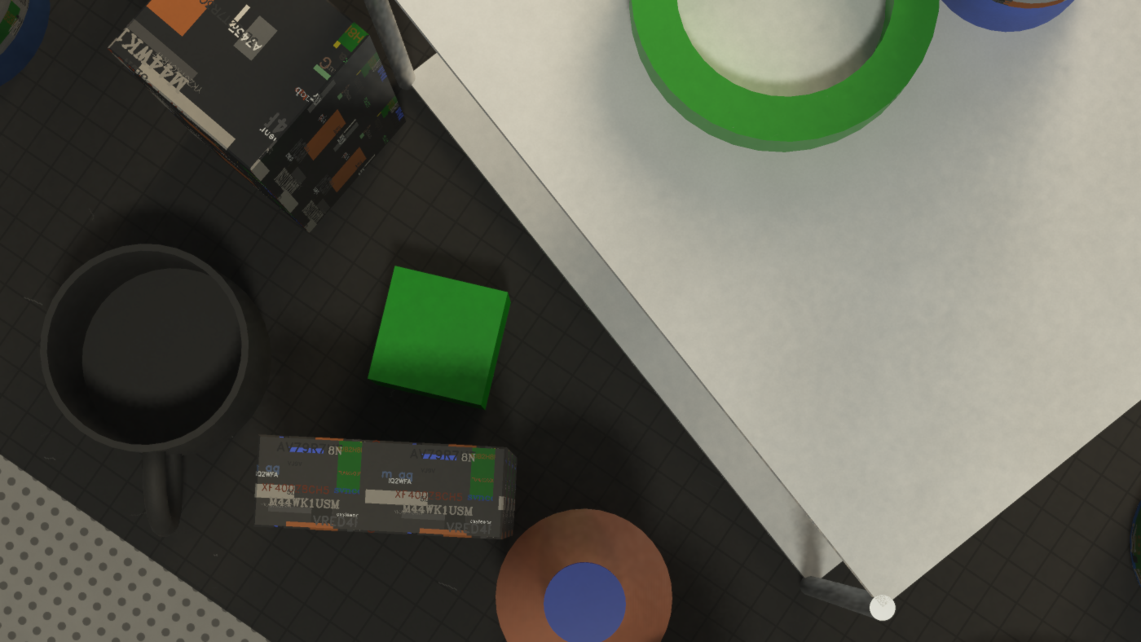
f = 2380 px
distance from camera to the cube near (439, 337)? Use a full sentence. The cube near (439, 337) has a depth from the camera of 1049 mm.
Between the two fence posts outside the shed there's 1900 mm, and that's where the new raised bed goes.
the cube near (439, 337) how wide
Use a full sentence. The span of the cube near (439, 337) from edge to edge is 53 mm.
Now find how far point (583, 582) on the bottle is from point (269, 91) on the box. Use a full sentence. The vector from point (269, 91) on the box to point (583, 582) on the bottle has a length of 221 mm.
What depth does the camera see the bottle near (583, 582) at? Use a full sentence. The range from the camera to the bottle near (583, 582) is 869 mm.
